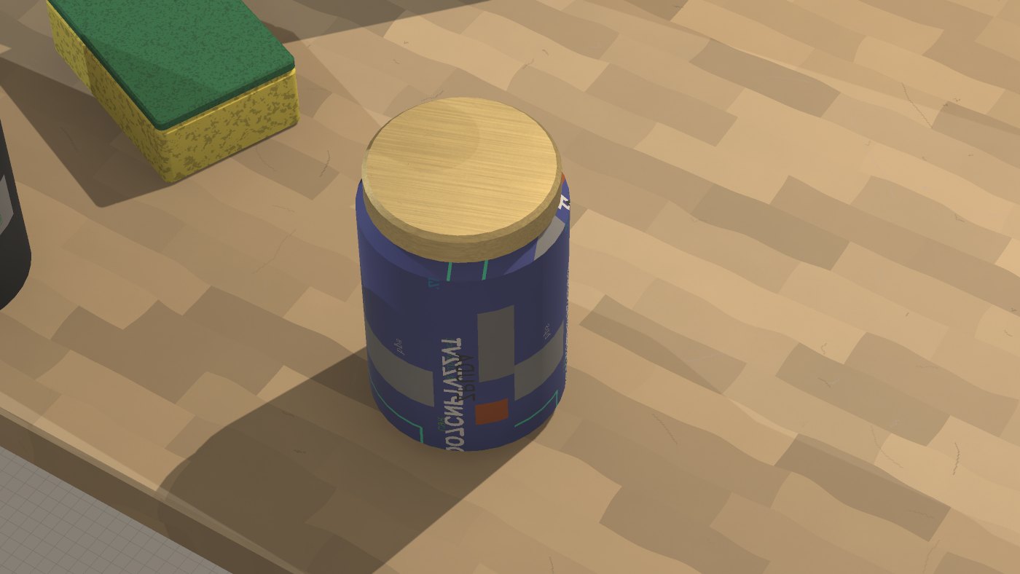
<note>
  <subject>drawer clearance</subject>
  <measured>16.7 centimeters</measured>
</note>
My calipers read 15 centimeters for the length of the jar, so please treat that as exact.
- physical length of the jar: 15 centimeters
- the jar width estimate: 8.2 centimeters
